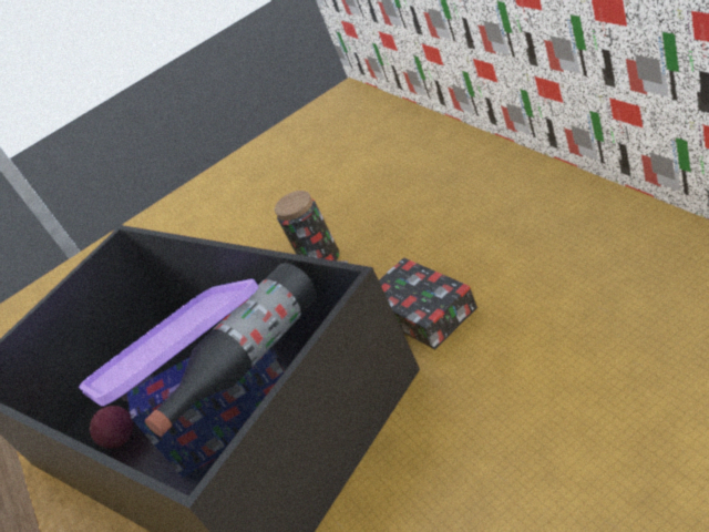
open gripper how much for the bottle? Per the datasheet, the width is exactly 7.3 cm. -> 7.3 cm
